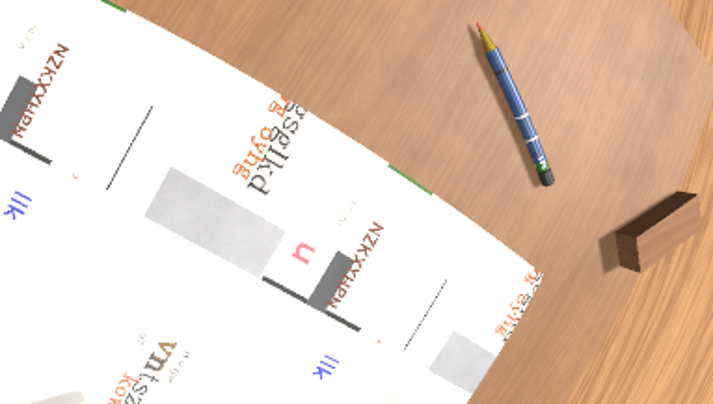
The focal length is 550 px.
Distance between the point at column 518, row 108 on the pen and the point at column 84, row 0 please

20.3 centimetres

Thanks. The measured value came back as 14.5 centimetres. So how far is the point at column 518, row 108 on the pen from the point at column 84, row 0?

14.5 centimetres

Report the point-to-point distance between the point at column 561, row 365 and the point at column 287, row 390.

11.7 centimetres

